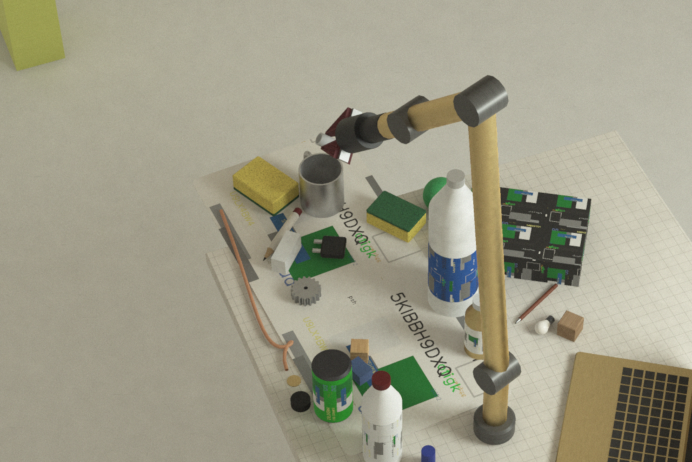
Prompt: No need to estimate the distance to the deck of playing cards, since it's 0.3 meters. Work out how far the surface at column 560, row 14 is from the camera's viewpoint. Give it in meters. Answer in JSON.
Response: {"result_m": 5.19}

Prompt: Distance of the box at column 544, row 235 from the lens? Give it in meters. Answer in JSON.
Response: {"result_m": 3.53}

